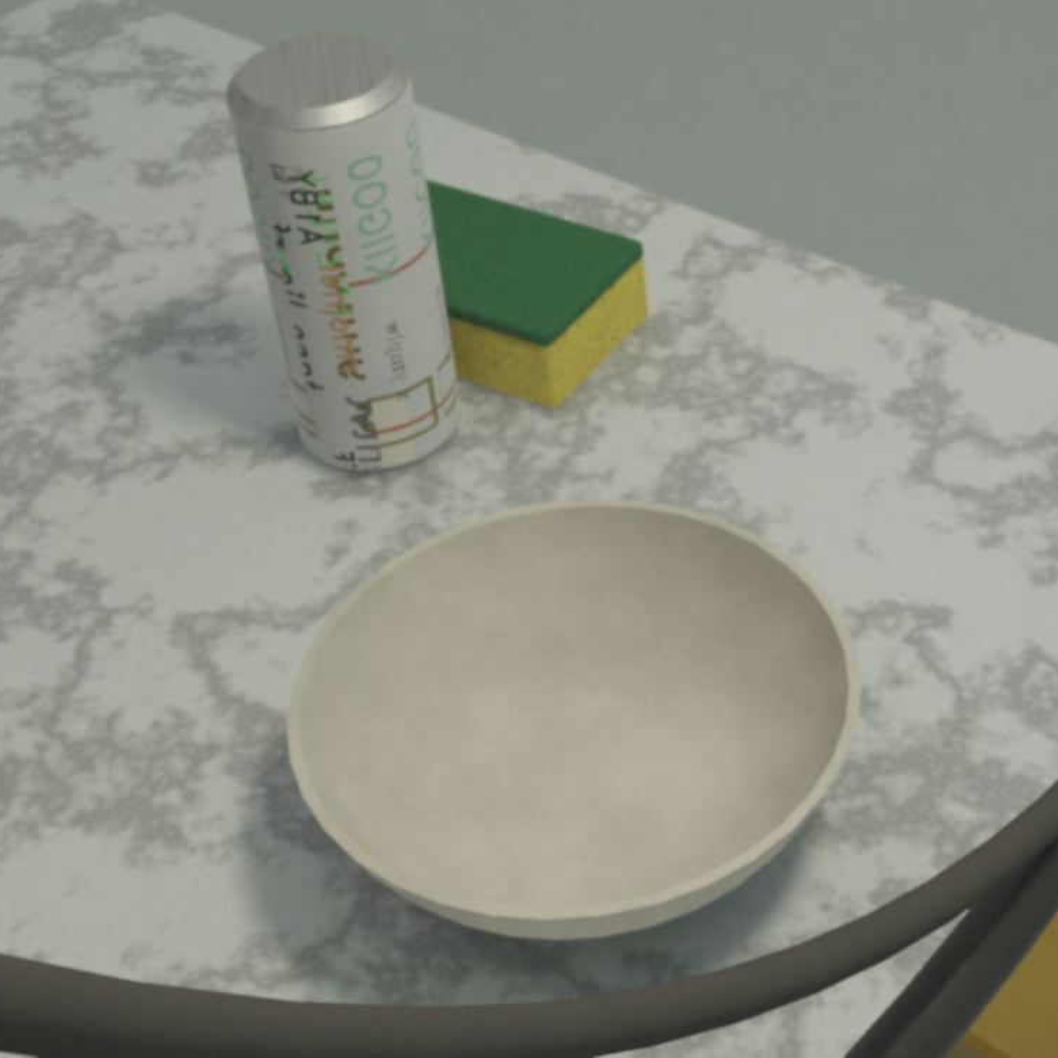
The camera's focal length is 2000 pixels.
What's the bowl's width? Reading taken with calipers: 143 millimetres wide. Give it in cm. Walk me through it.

True size = 14.3 cm (from the question)
Answer: 14.3 cm
